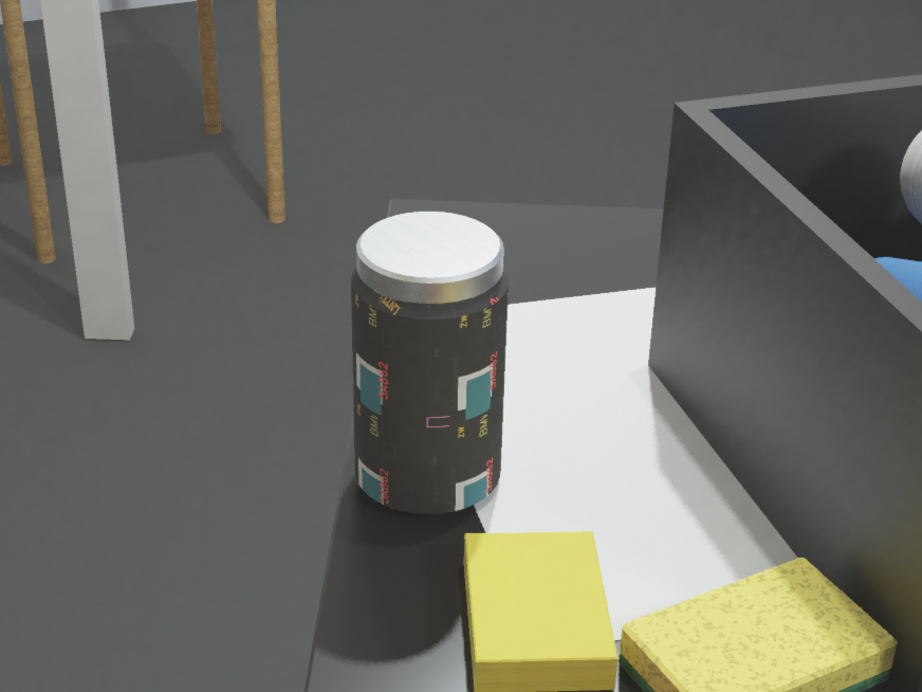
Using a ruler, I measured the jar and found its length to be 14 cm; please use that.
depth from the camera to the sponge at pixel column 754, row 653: 63.3 cm
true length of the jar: 14 cm
